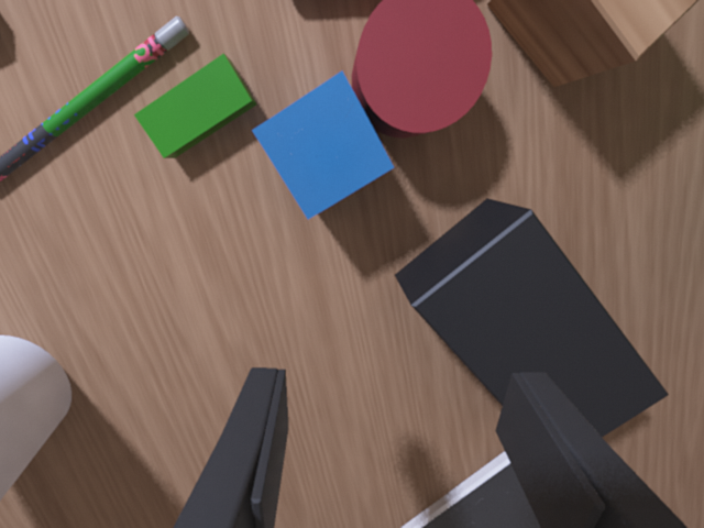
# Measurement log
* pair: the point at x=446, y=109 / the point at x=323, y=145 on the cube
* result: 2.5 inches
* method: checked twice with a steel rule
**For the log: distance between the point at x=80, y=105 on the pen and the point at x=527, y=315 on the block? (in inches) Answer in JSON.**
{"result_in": 11.2}

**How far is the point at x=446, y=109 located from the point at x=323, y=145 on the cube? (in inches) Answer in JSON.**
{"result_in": 2.5}

